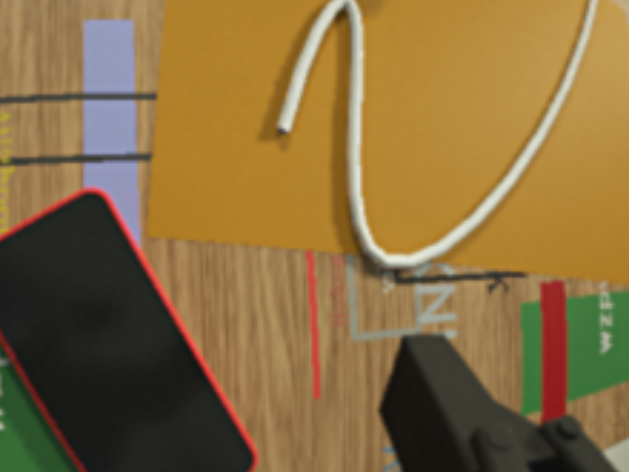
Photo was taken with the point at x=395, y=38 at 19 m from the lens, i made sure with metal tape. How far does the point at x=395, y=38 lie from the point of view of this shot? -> 19 m can't be right. It looks like about 0.276 m.
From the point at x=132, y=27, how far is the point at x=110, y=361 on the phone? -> roughly 0.154 m
